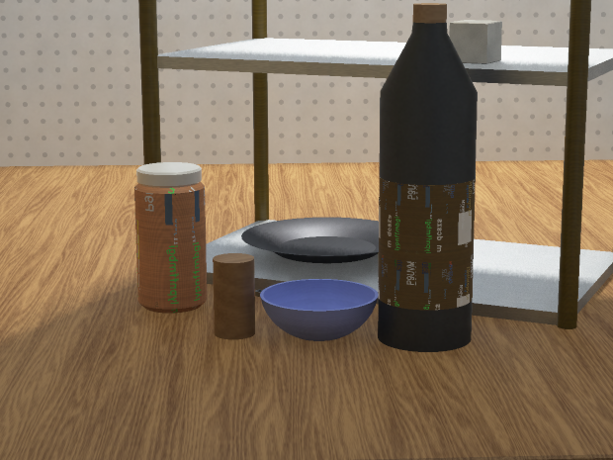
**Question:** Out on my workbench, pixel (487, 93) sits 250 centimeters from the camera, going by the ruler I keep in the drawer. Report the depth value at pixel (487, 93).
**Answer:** 250 centimeters

